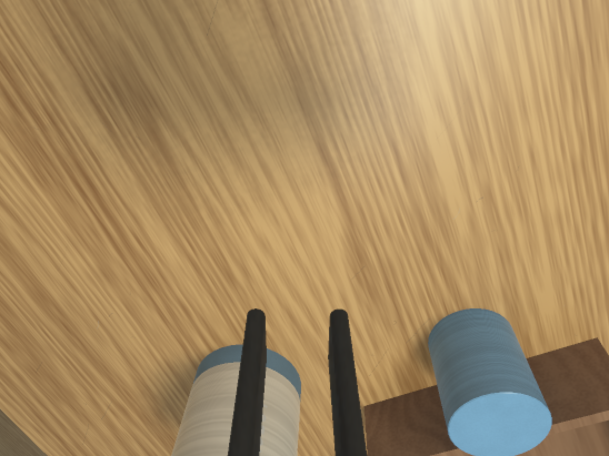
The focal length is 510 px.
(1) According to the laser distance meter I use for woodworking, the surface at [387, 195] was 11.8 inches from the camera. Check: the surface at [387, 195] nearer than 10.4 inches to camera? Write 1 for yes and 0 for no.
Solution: 0
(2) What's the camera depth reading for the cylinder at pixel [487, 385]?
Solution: It's 11.2 inches away.
